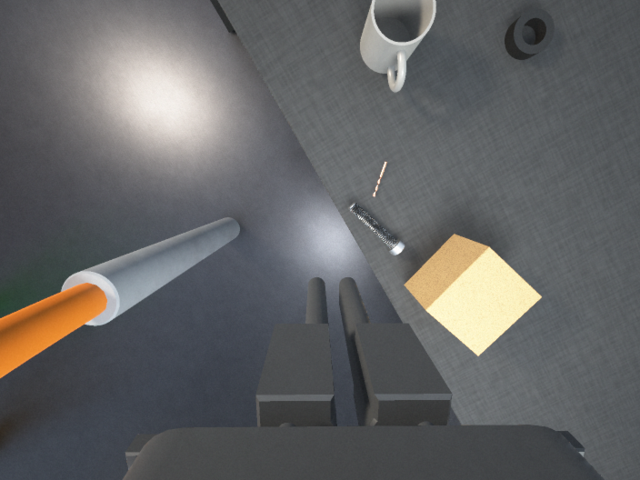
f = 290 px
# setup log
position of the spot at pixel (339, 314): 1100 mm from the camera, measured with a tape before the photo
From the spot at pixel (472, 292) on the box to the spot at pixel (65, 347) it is 1451 mm.
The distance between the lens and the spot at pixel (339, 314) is 1100 mm.
